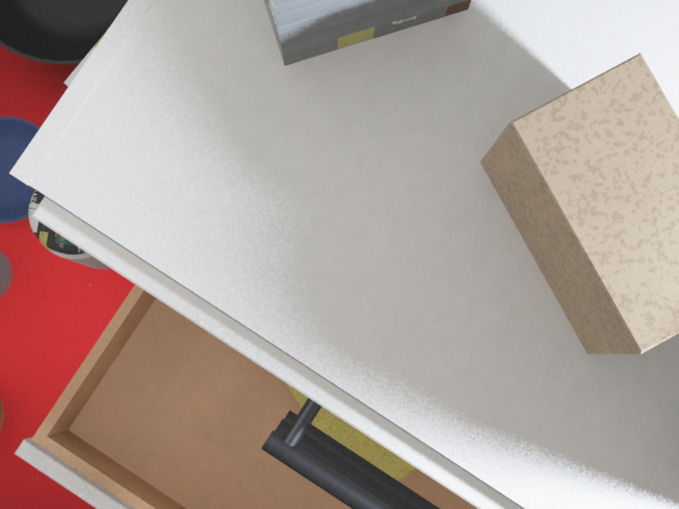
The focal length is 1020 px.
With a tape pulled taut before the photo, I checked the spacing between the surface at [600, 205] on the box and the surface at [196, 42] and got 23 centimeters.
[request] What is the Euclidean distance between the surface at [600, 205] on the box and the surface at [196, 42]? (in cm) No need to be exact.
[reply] 23 centimeters
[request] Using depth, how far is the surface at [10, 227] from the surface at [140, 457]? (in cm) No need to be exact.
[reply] 29 centimeters
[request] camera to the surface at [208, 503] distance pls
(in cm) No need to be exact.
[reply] 90 centimeters
